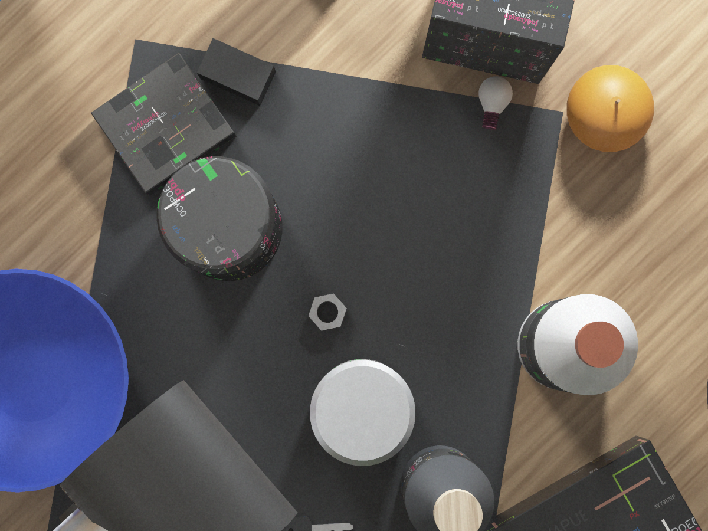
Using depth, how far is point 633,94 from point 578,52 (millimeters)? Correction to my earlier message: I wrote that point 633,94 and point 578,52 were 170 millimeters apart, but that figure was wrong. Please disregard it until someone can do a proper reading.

78 millimeters

